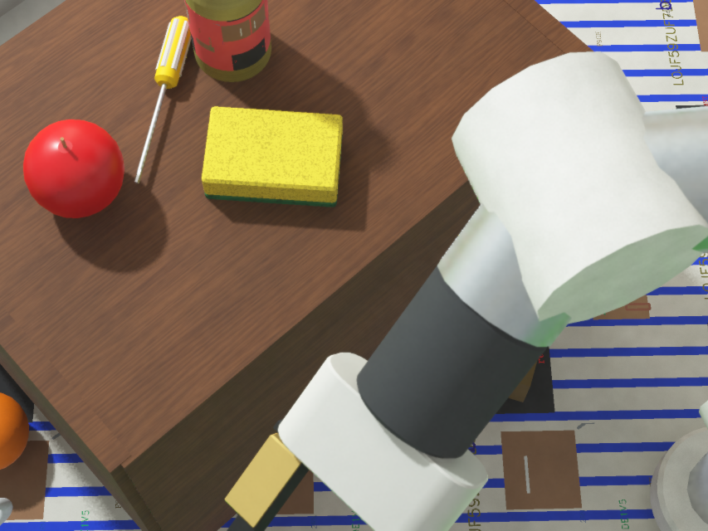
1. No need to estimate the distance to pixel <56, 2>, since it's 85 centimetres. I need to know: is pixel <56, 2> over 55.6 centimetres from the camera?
yes
